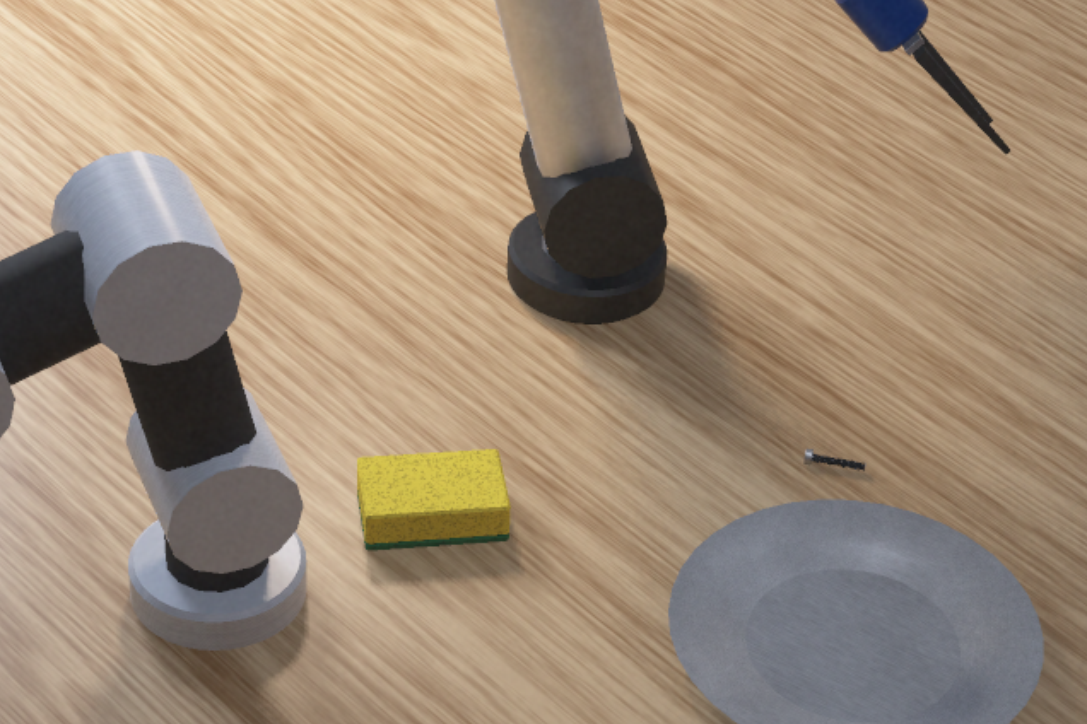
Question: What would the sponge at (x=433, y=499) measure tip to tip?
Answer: About 0.11 m

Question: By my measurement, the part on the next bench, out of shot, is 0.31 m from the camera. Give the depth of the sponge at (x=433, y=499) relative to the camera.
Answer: About 1.9 m

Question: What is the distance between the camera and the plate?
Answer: About 1.88 m

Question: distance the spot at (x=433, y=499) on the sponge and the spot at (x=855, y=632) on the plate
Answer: About 0.32 m

